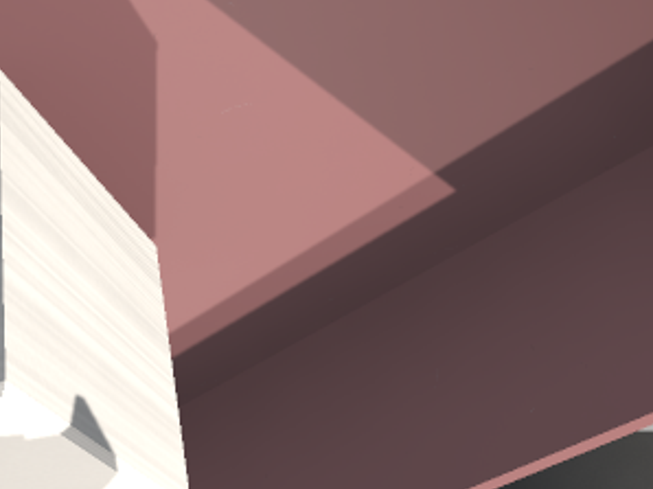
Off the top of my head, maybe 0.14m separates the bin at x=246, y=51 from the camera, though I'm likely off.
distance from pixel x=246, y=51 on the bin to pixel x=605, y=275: 0.09m.
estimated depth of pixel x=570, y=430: 0.19m.
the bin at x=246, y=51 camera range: 0.16m.
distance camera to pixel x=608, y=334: 0.19m.
